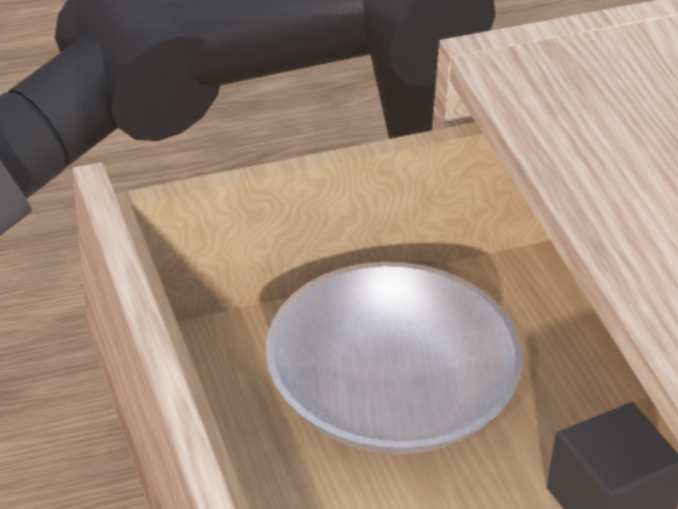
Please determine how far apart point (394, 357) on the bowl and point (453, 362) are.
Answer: 2.4 cm
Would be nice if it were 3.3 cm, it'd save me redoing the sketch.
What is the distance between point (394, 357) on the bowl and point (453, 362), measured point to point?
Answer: 2.4 cm
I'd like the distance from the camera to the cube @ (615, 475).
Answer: 64.8 cm
